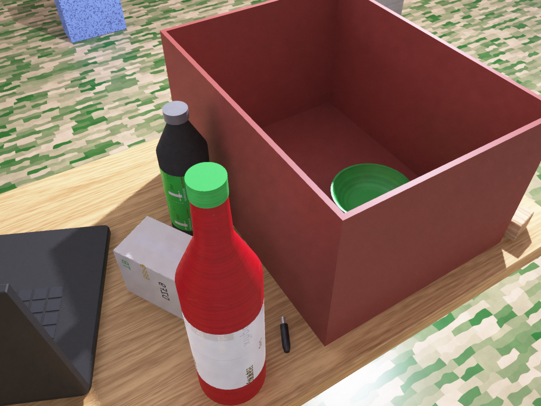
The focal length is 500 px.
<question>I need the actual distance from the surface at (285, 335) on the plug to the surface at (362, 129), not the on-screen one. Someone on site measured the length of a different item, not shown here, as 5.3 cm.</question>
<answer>42.2 cm.</answer>
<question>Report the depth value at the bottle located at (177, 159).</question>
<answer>60.5 cm.</answer>
